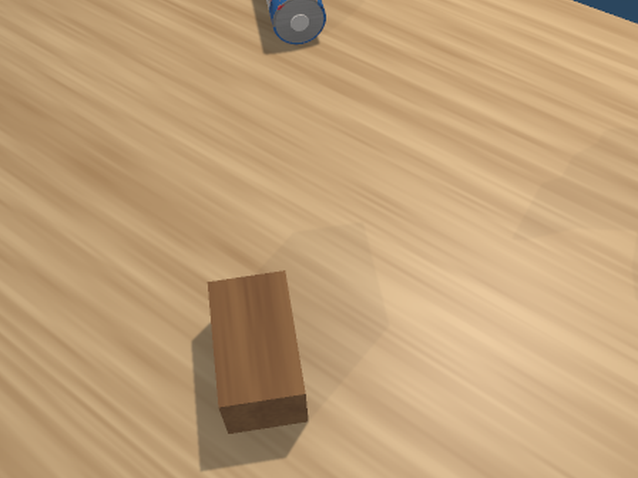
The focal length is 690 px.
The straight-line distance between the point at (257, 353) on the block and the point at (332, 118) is 13.5 cm.
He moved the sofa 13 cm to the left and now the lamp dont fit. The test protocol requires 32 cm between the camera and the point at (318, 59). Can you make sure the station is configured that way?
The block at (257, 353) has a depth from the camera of 22 cm.
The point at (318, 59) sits 34.3 cm from the camera.
